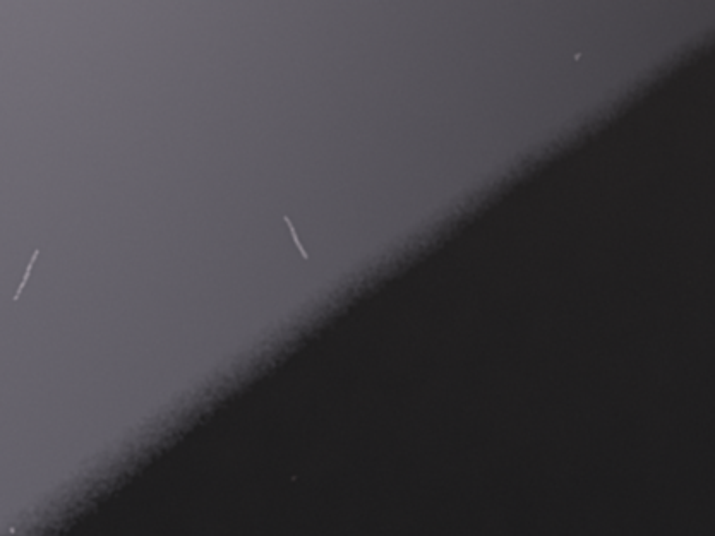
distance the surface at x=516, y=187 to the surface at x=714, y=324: 3 cm
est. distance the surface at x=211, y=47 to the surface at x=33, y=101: 2 cm
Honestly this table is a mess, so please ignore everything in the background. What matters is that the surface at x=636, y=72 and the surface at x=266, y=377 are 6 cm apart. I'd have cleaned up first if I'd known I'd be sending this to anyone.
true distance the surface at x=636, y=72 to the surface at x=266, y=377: 6 cm
